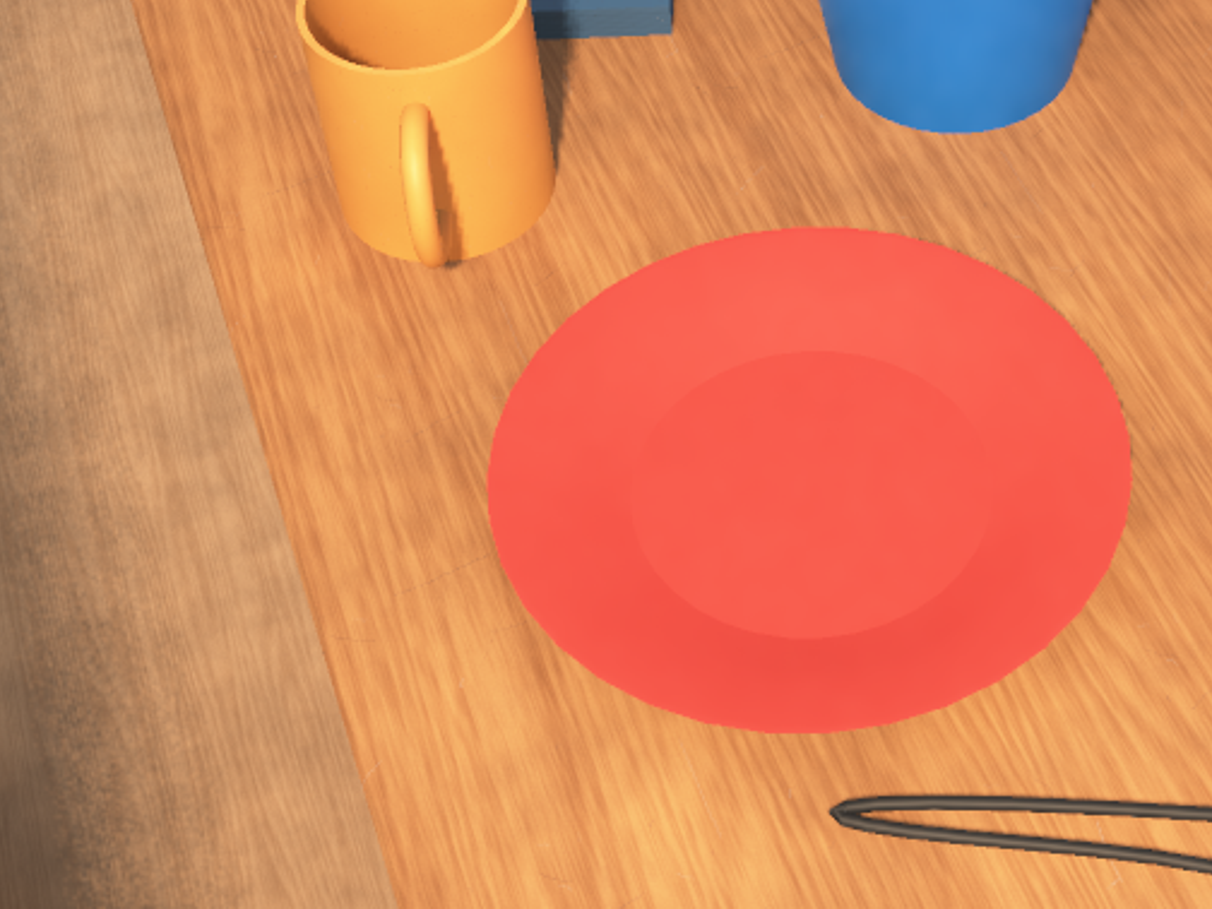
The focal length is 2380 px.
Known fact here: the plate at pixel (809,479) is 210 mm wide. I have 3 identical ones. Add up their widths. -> 630 mm.
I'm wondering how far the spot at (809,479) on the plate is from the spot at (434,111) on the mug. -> 183 mm.
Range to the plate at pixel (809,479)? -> 799 mm.
